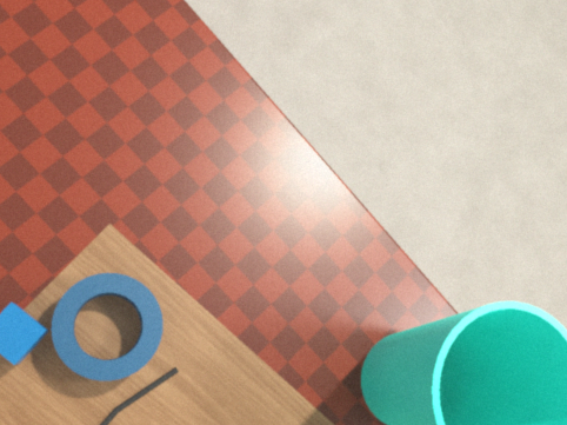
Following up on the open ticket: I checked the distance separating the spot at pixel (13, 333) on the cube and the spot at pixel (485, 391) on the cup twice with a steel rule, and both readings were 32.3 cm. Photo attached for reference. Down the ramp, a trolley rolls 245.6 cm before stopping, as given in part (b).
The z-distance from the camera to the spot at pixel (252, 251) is 50.5 cm.
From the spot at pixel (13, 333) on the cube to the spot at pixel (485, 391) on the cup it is 32.3 cm.
